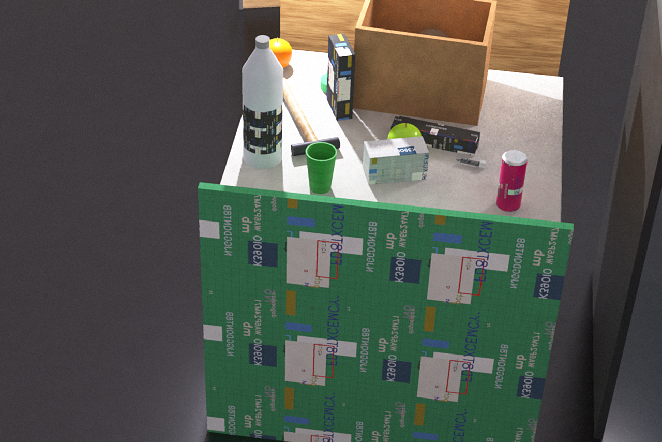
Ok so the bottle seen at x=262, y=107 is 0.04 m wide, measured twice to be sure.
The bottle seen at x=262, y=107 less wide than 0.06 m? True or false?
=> true
